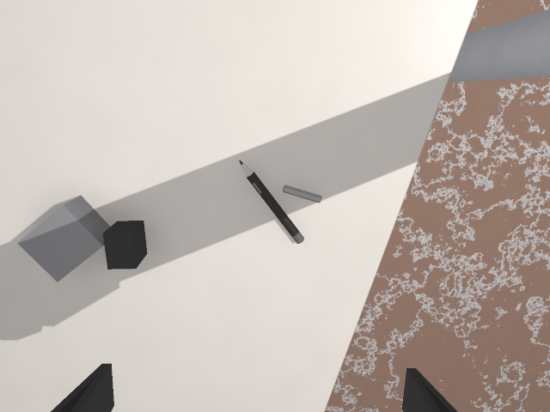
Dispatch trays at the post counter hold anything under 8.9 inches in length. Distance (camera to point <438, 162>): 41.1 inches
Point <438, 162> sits 41.1 inches from the camera.
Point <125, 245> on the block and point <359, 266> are 8.5 inches apart.
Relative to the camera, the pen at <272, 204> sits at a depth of 14 inches.
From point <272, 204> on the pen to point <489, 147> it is 35.3 inches.
